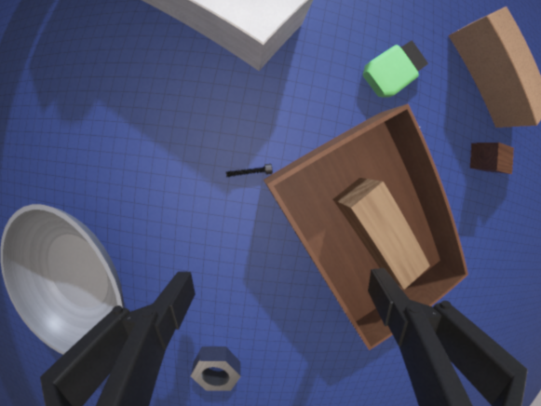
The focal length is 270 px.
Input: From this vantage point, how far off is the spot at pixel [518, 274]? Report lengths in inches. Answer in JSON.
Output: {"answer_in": 7.8}
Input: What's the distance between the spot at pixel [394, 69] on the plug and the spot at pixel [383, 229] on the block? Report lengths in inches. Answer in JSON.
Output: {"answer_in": 4}
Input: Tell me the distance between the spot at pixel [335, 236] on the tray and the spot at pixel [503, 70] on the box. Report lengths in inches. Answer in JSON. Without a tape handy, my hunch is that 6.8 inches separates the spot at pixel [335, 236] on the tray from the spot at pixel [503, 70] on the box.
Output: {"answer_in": 7.1}
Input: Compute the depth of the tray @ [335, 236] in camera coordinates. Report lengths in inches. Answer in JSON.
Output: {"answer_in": 6.6}
